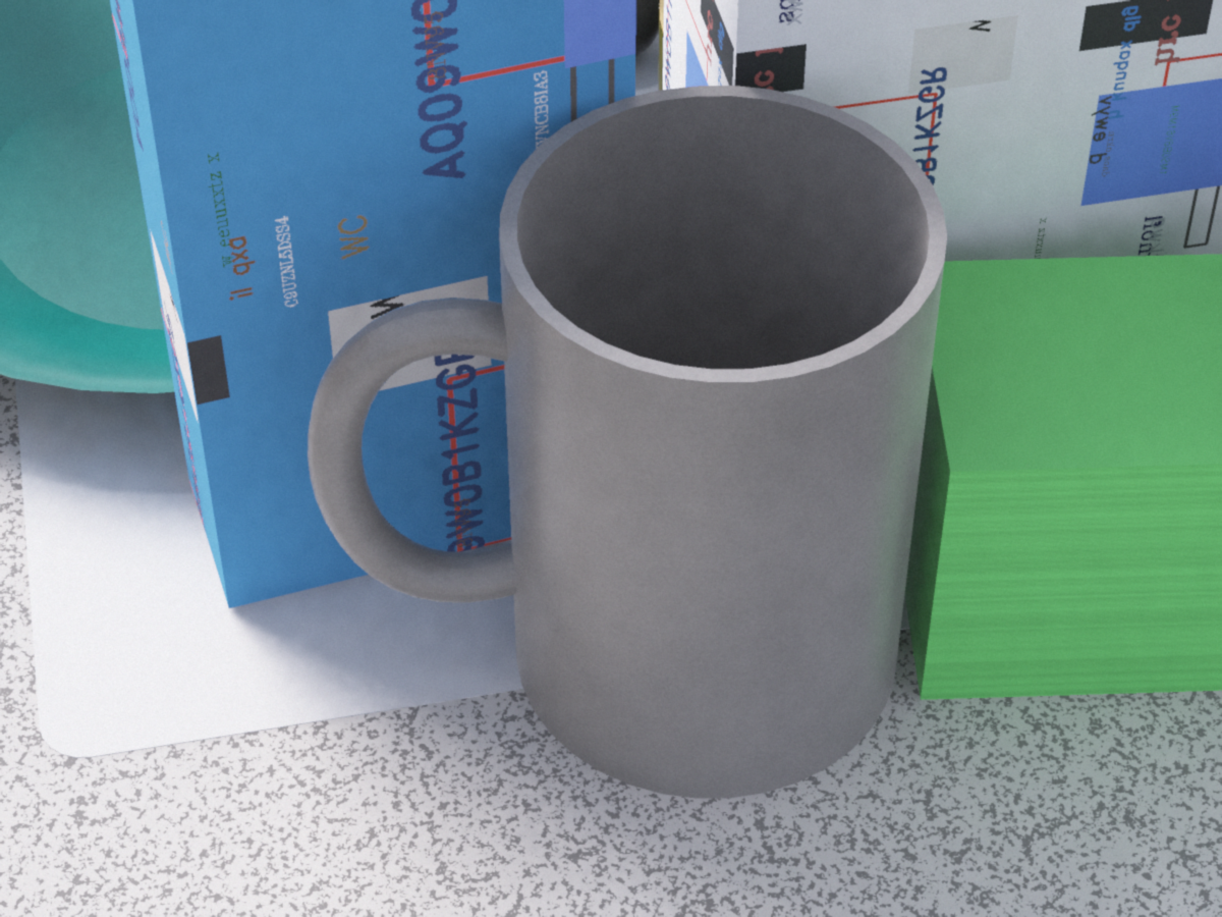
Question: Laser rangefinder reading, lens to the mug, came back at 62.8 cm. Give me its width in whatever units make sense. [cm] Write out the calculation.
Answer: Distance from the camera ≈ 62.8 cm (your figure)
Opposite edges: (316, 394), (918, 466)
Span in pixels = √((918 - 316)² + (466 - 394)²) = 606 px
Focal length ≈ 2690 px
True span = distance from the camera × span in pixels / focal length = 62.8 × 606 / 2690 = 14.1 cm
